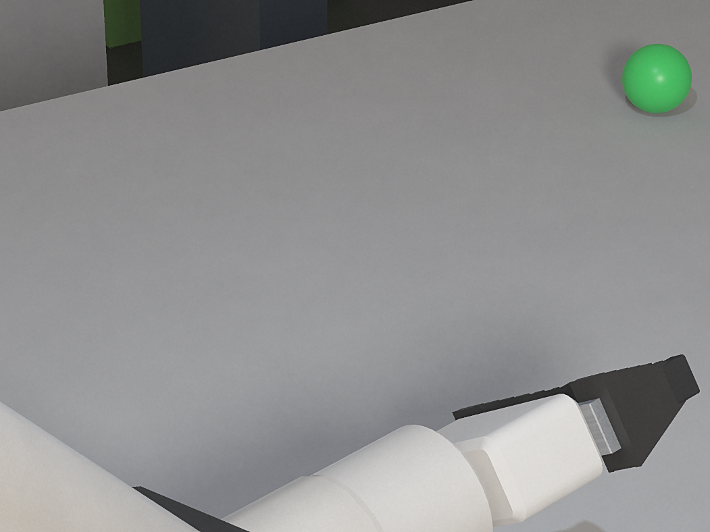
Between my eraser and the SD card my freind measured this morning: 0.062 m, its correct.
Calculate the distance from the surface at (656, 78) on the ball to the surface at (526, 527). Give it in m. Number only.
0.451
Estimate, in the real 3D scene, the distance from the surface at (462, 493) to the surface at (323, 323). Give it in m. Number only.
0.343
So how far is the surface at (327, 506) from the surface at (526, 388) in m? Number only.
0.316
